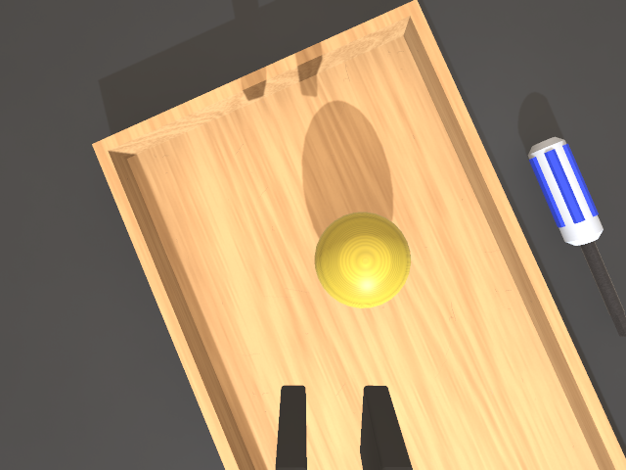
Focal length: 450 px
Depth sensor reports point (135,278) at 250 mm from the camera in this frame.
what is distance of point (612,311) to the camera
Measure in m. About 0.226m
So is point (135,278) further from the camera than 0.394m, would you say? No
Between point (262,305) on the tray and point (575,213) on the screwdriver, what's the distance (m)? About 0.167m
